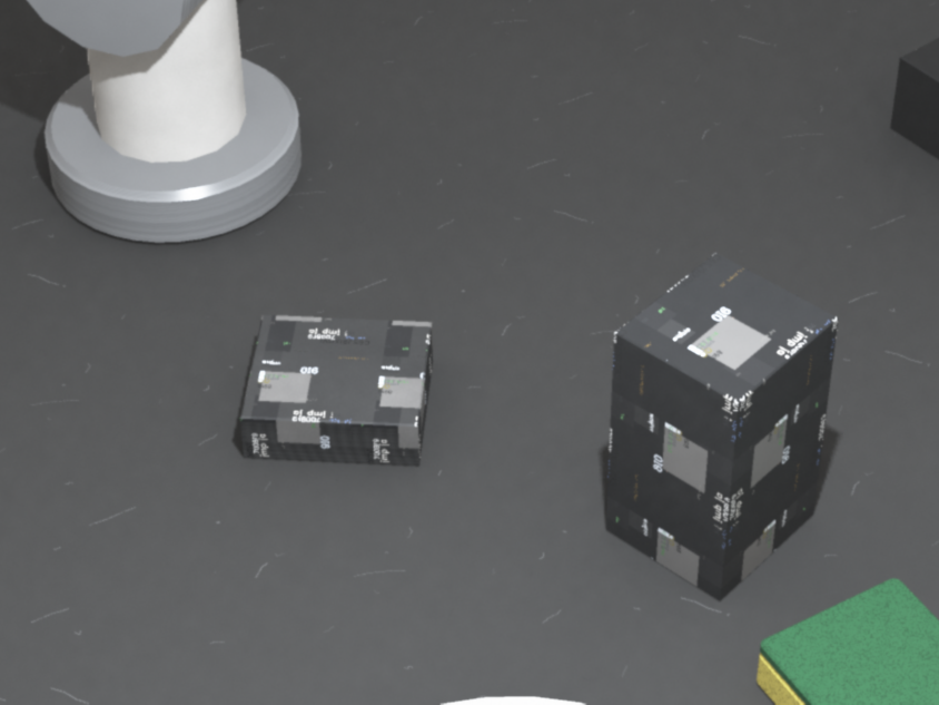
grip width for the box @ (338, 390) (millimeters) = 87
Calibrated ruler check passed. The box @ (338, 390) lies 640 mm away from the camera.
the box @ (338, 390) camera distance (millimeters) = 640
